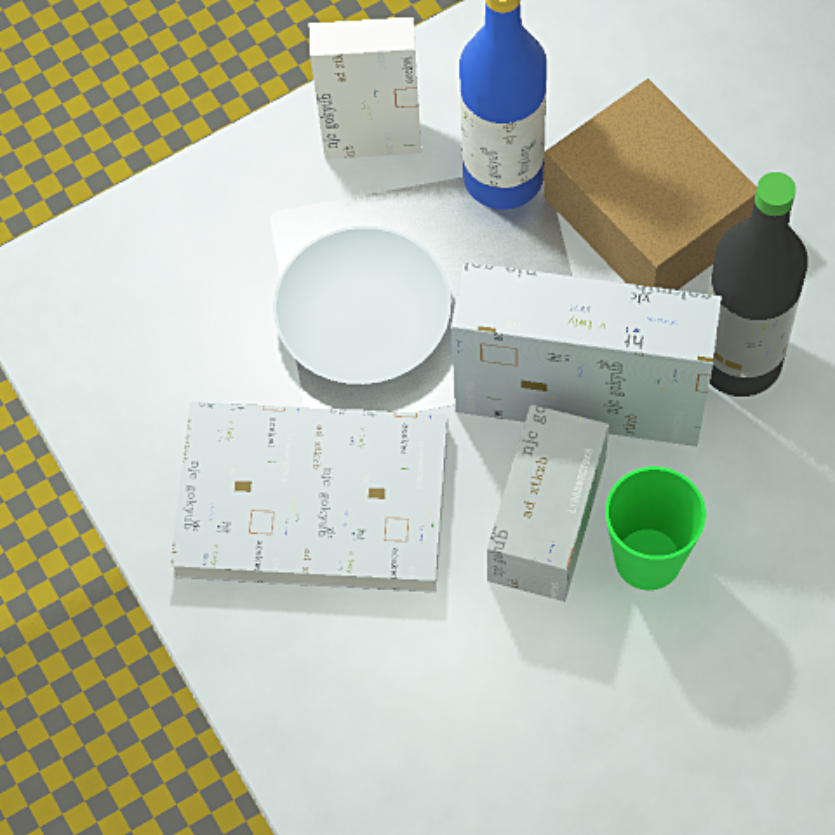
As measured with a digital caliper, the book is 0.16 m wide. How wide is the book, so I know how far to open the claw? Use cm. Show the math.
Actual size = 16.0 cm (from the question)
Answer: 16.0 cm
